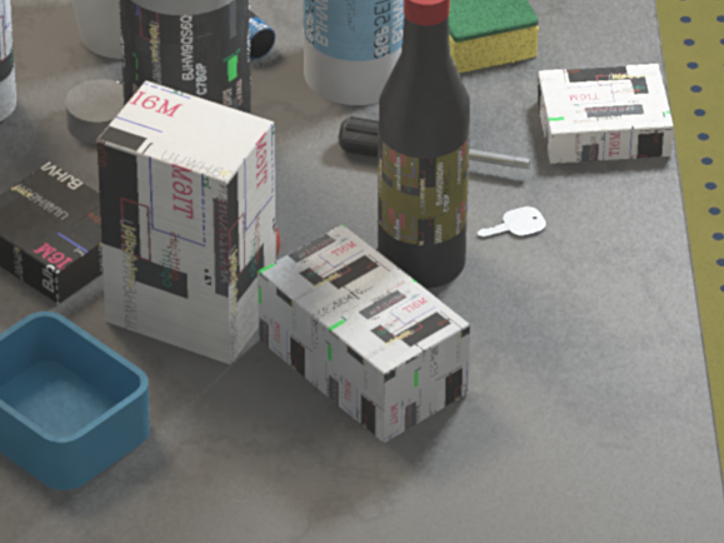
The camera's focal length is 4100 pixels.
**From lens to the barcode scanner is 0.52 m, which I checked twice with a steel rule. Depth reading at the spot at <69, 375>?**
approximately 2.69 m

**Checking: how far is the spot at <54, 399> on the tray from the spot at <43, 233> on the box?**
approximately 0.14 m

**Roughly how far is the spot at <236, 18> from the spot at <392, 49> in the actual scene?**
approximately 0.16 m

